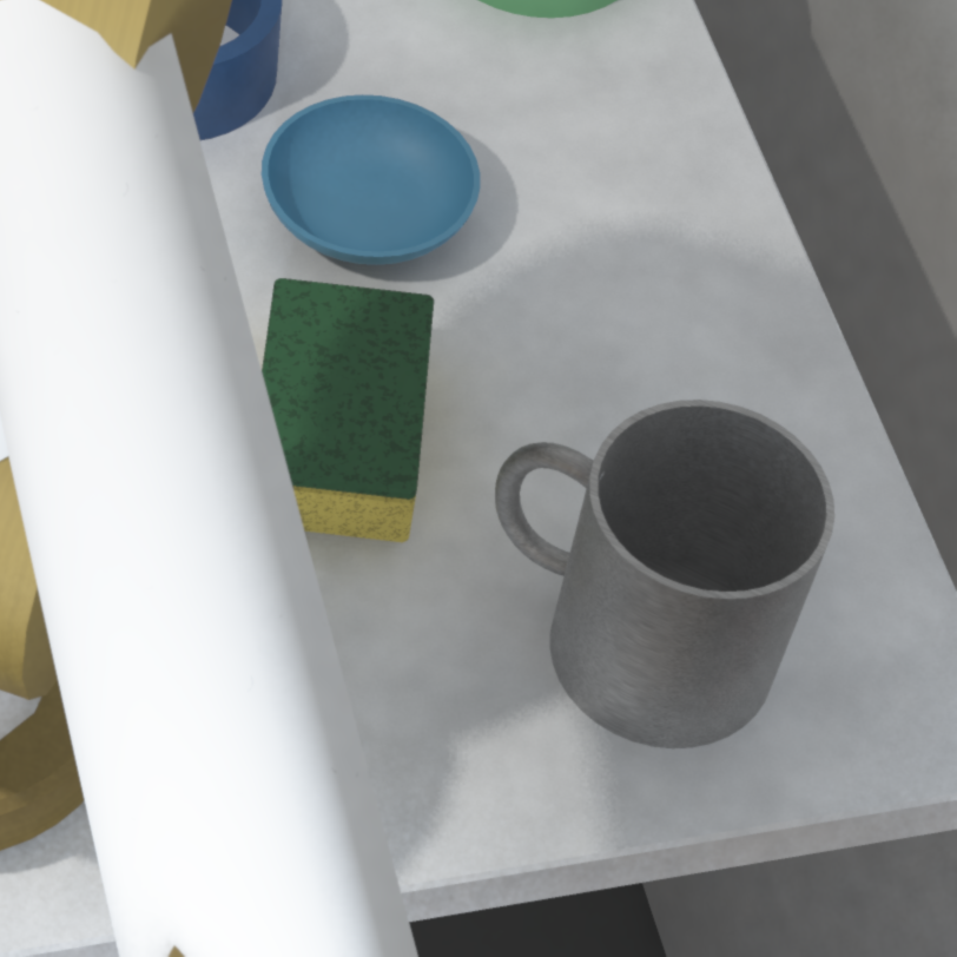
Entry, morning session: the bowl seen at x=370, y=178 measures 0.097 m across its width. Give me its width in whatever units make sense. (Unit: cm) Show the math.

Real size ≈ 9.7 cm (as stated)
Answer: 9.7 cm
